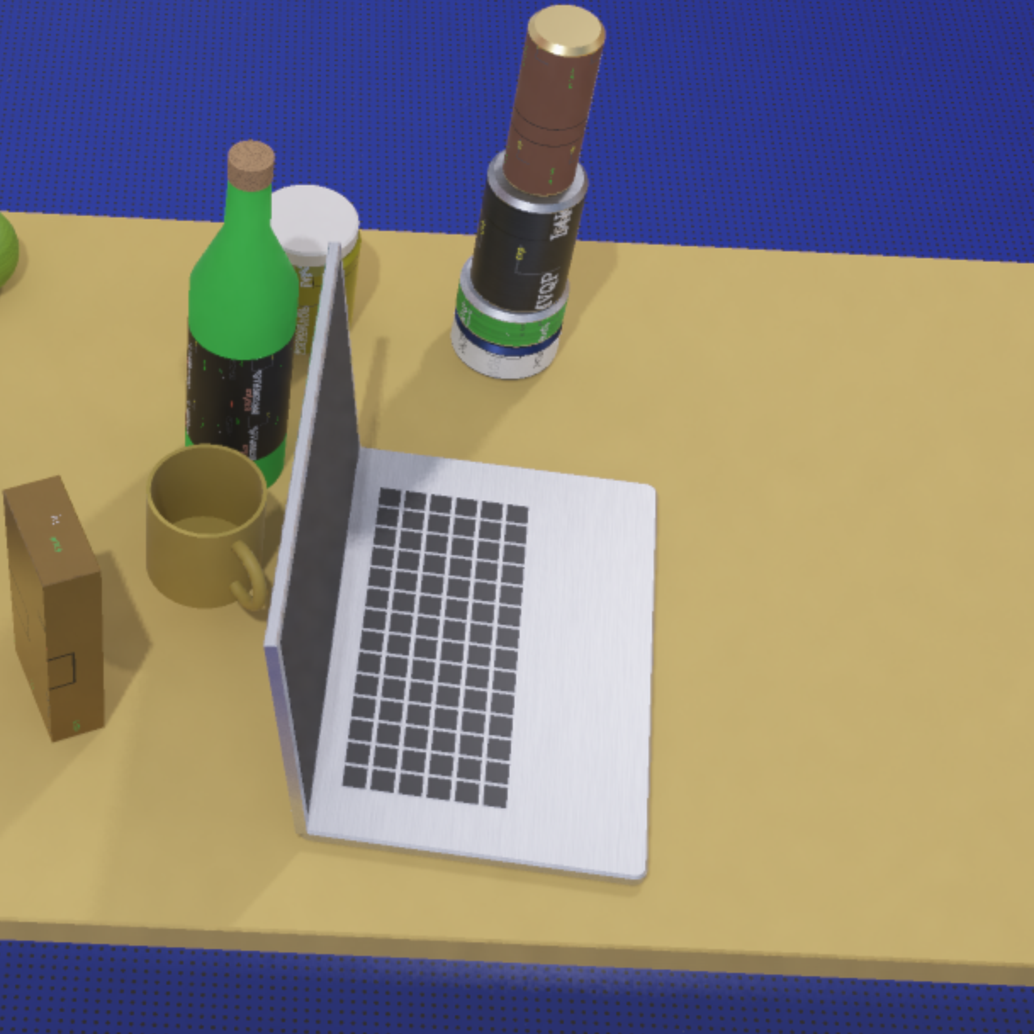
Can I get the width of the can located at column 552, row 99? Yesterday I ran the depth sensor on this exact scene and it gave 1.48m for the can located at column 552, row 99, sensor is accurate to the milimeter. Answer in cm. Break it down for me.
Distance from the camera ~ 148.0 cm, as given
Edges: (516, 93), (589, 107)
Apparent size = sqrt((589 - 516)**2 + (107 - 93)**2) = 74 px
Focal length ~ 2130 px
Actual size = distance from the camera * apparent size / focal length = 148.0 * 74 / 2130 = 5.1 cm
